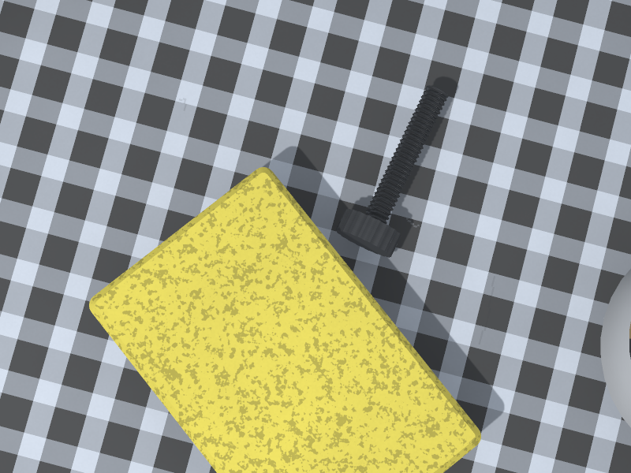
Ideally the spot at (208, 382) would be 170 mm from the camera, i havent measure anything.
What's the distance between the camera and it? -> I'd estimate 451 mm.
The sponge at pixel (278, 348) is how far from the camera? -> 453 mm, roughly.
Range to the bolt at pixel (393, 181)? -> Roughly 473 mm from the viewpoint.
